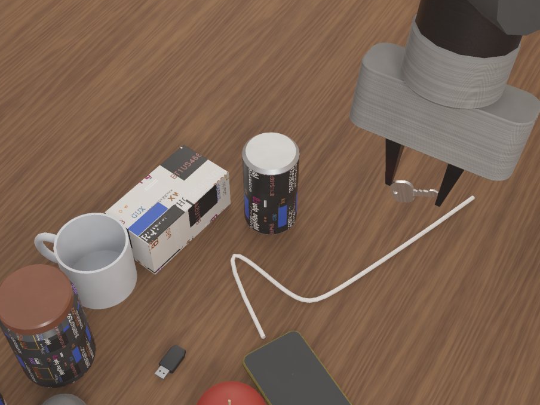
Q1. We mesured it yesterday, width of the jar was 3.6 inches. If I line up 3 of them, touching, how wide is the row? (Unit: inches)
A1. That comes to 10.8 inches.

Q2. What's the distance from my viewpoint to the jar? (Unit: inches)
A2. 34.8 inches from the camera.

